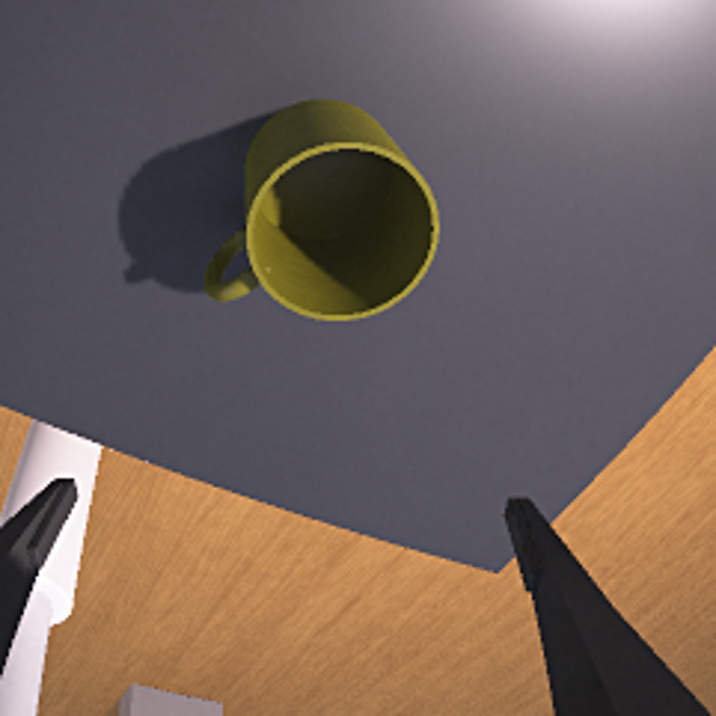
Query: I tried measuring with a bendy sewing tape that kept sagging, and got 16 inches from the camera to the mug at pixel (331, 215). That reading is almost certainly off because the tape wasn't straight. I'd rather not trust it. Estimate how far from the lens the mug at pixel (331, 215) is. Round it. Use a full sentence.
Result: Seen from the camera, the mug at pixel (331, 215) lies at a depth of 15 inches.
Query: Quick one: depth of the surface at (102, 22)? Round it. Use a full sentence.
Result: The distance between the lens and the surface at (102, 22) is 12 inches.
